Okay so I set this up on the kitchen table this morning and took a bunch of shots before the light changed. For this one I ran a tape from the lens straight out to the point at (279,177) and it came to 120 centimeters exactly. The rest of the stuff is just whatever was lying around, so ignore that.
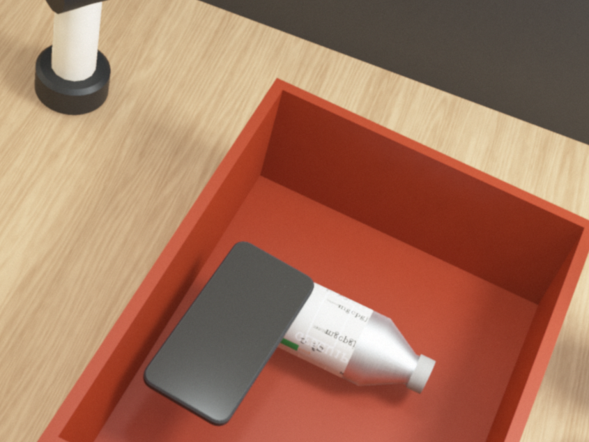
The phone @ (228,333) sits 101.9 centimeters from the camera.
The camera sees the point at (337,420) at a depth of 106.7 centimeters.
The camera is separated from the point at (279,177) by 120 centimeters.
